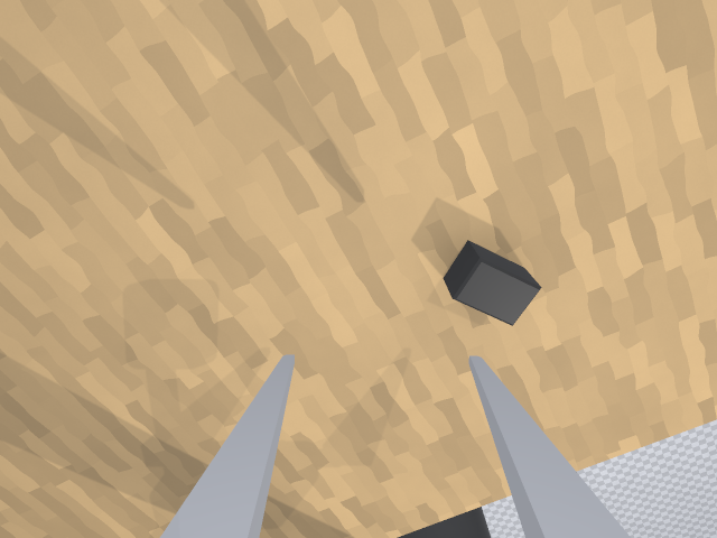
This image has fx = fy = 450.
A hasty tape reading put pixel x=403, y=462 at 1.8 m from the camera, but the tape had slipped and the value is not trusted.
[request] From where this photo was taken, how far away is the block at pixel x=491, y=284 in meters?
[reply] 0.22 m
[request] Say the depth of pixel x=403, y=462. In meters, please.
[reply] 0.31 m
